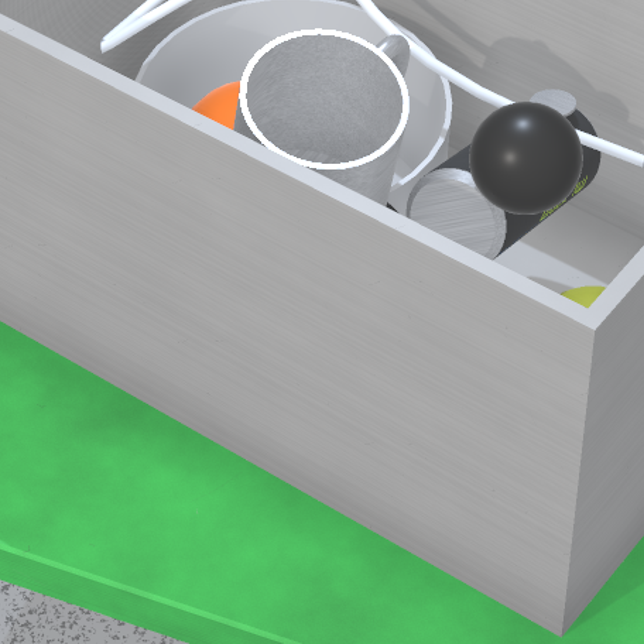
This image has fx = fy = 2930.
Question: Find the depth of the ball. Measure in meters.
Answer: 1.37

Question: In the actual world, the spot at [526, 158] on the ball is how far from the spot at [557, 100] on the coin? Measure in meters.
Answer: 0.14

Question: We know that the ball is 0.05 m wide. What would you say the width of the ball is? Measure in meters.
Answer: 0.05

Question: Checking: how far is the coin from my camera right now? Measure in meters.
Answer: 1.42

